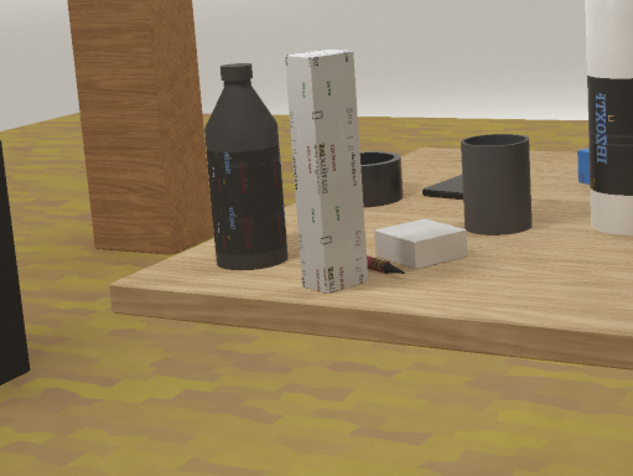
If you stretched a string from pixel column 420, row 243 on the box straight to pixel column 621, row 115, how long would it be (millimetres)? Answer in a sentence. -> My estimate is 236 mm.
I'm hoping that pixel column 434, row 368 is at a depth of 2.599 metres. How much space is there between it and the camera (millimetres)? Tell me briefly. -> Depth: 2851 mm.
